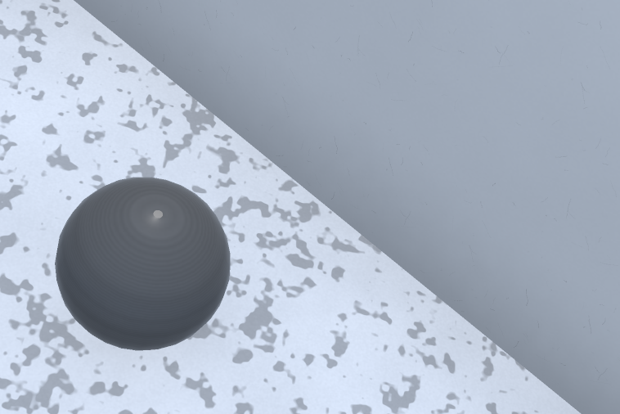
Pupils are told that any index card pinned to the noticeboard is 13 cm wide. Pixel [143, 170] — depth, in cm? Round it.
31 cm.
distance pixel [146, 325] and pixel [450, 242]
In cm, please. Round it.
8 cm.
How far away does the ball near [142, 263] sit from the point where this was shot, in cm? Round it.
25 cm.
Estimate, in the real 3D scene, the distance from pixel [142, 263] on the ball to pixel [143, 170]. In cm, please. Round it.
6 cm.
